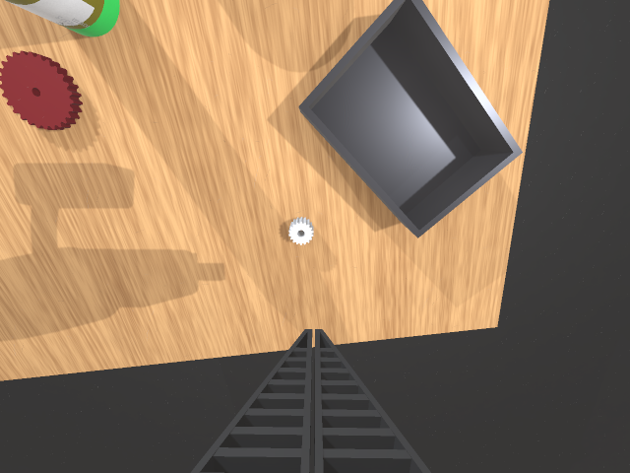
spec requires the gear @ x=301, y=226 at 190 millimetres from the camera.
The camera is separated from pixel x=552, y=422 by 1769 millimetres.
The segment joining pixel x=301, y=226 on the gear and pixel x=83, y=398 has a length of 2236 millimetres.
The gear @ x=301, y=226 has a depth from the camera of 234 millimetres.
